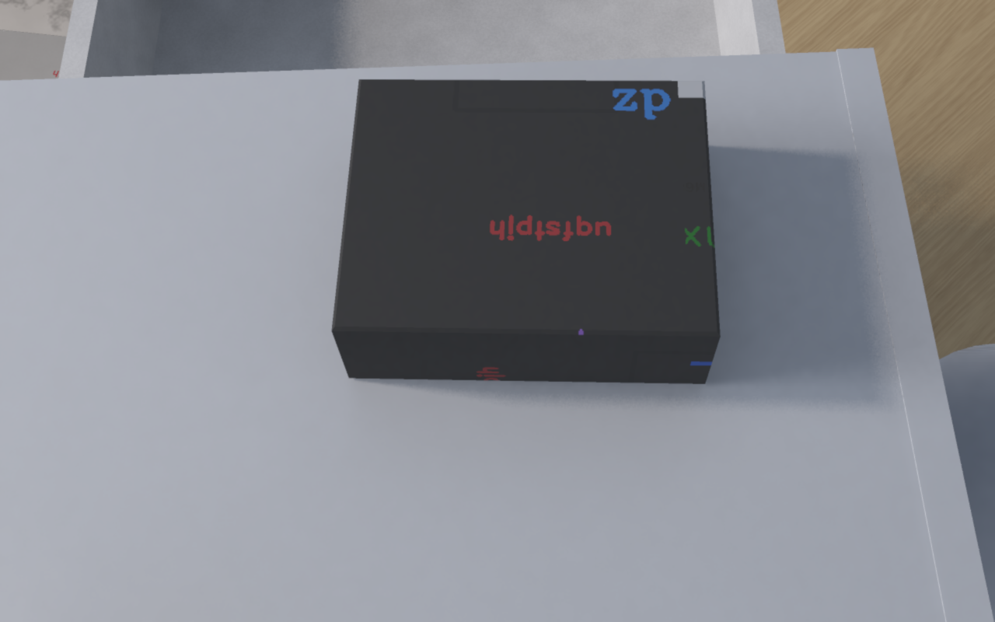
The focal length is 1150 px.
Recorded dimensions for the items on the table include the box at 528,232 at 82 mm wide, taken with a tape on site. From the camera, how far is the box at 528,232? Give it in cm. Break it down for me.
Actual size ≈ 8.2 cm (from the question)
Edge pixels: (343, 228), (714, 232)
Size in pixels = √((714 − 343)² + (232 − 228)²) = 371 px
Distance from the camera = focal length × actual size / size in pixels = 1150 × 8.2 / 371 = 25.4 cm
